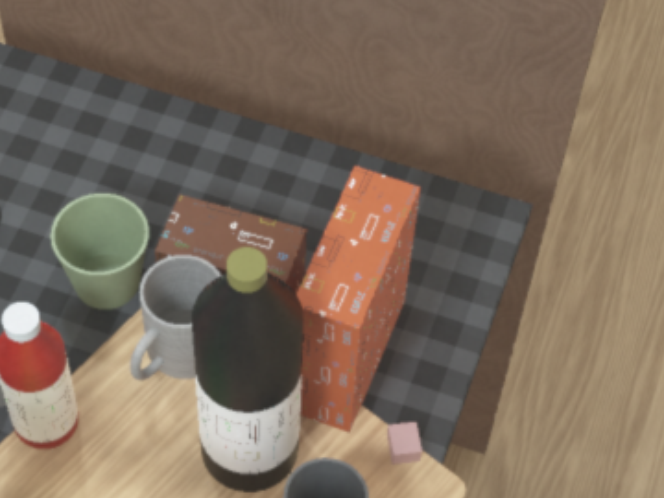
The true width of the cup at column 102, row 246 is 0.08 m.
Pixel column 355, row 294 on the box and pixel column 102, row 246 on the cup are 0.33 m apart.
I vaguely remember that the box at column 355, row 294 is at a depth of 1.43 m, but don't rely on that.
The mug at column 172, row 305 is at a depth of 1.55 m.
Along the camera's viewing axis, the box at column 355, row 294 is 1.35 m out.
